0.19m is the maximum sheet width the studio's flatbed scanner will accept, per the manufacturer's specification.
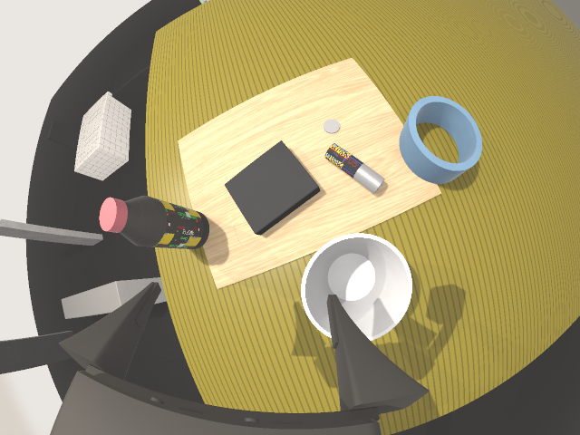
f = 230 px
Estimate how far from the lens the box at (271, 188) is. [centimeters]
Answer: 25.4 cm
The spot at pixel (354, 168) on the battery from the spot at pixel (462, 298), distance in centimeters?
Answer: 20.4 cm
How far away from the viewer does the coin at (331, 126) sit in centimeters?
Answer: 27 cm
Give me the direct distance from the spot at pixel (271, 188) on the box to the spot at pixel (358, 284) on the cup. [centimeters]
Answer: 14.3 cm
